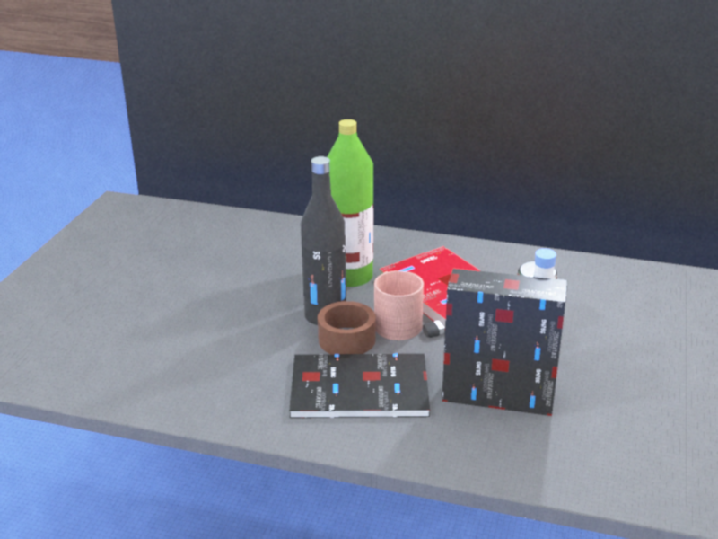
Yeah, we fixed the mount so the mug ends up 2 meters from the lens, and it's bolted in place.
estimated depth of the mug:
2 meters
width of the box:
0.21 meters
